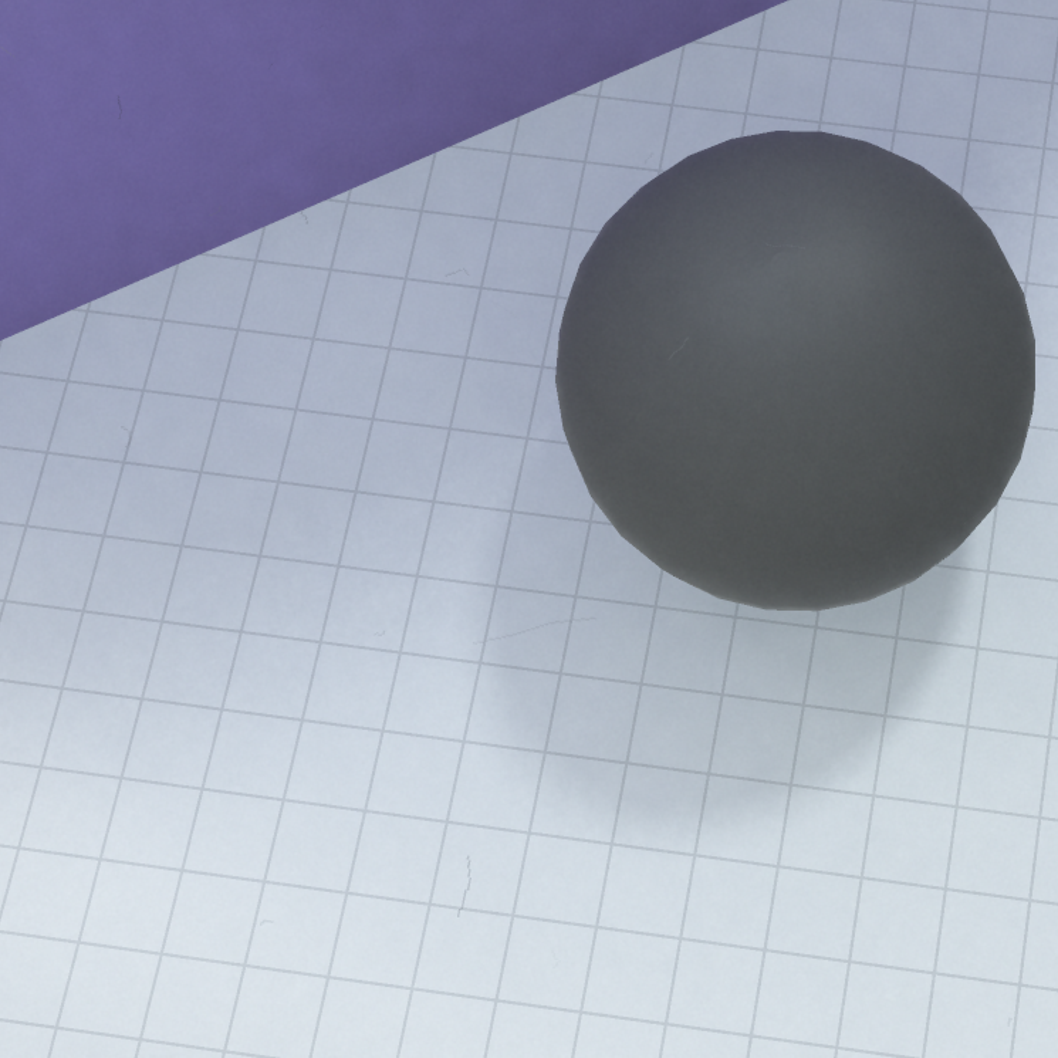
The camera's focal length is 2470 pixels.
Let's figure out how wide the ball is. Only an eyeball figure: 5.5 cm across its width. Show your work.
Distance from the camera ≈ 33.2 cm
Edge pixels: (555, 370), (1034, 370)
Size in the image = 1034 - 555 = 479 px
Real size = distance from the camera · size in the image / focal length = 33.2 · 479 / 2470 = 6.4 cm
